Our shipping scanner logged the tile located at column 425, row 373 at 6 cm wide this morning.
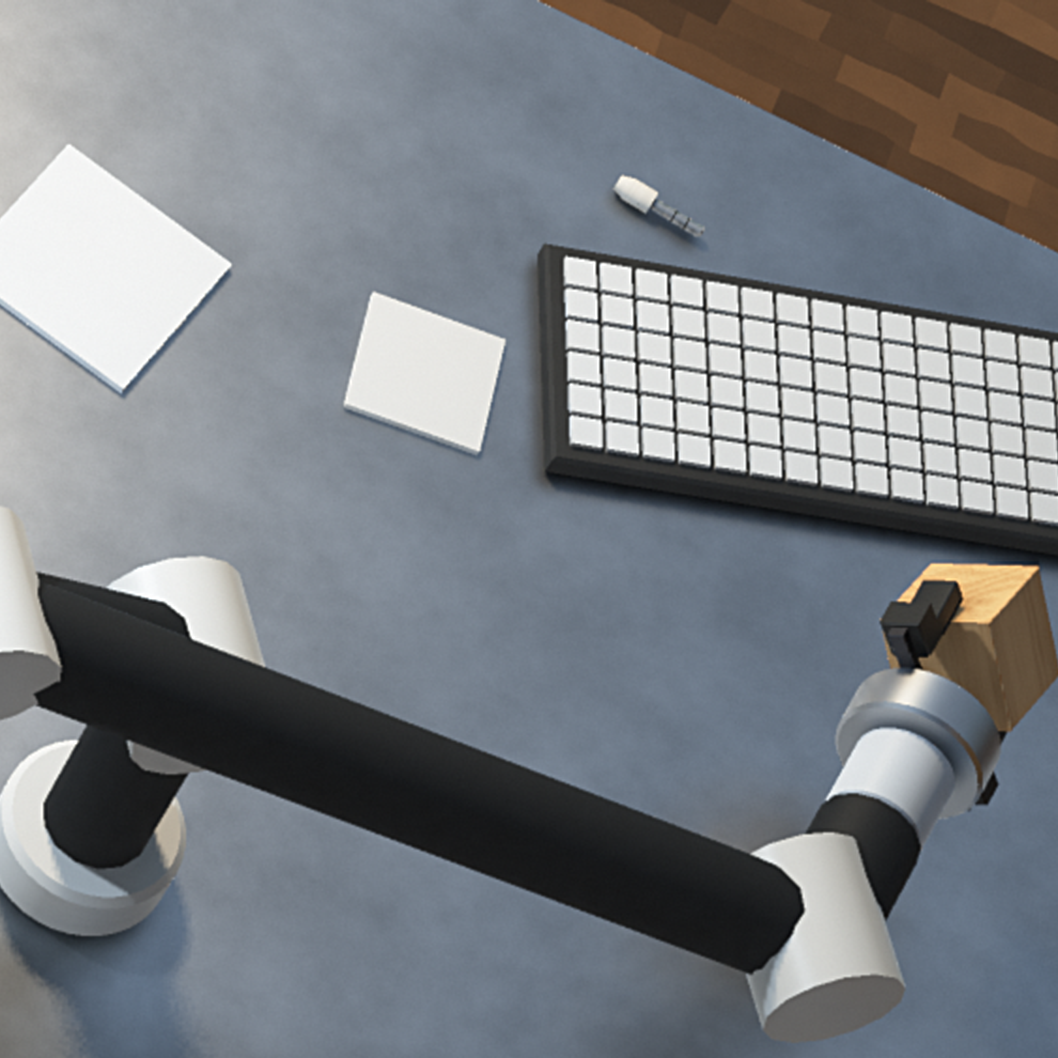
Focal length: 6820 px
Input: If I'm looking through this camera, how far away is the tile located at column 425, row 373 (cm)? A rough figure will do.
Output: 289
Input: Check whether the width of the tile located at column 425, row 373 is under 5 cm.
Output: Nope
